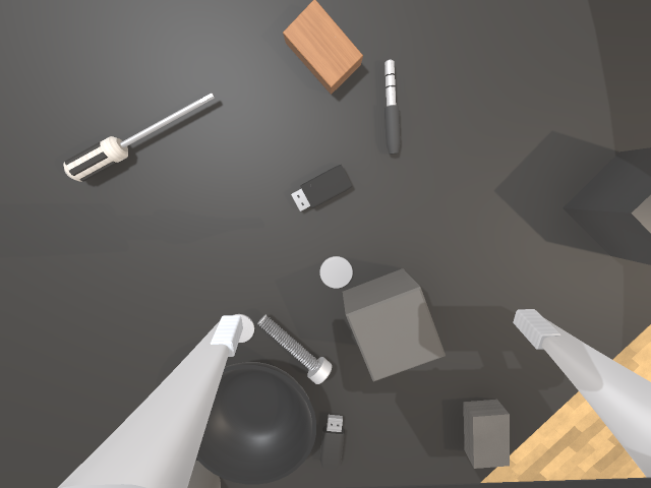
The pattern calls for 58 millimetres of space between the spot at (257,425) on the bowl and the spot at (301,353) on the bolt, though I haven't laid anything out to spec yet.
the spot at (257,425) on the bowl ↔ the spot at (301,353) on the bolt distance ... 79 millimetres.
